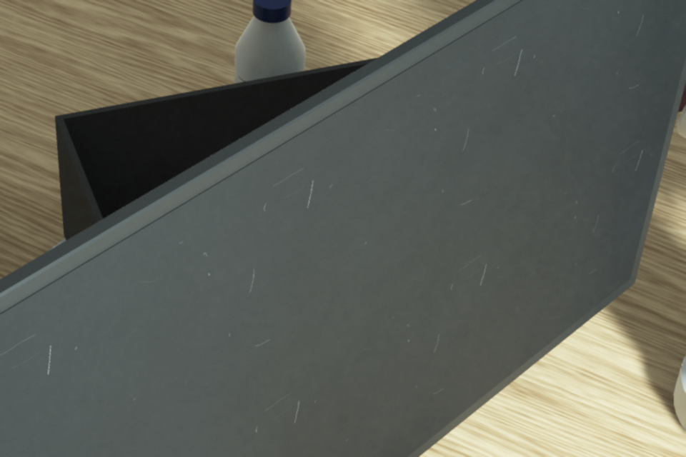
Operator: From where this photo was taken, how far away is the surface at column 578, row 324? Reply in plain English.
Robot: It's about 109.1 centimetres away.
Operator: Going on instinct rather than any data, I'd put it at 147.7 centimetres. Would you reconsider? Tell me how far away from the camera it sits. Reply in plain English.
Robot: 109.1 centimetres from the camera.
